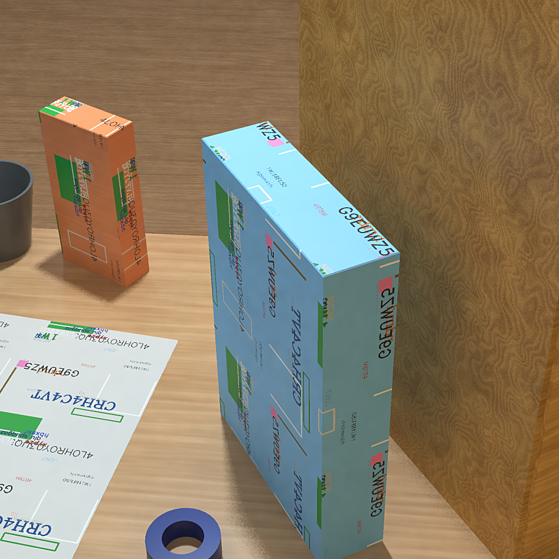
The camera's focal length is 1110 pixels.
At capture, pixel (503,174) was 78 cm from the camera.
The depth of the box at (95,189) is 122 cm.
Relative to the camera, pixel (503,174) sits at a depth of 78 cm.
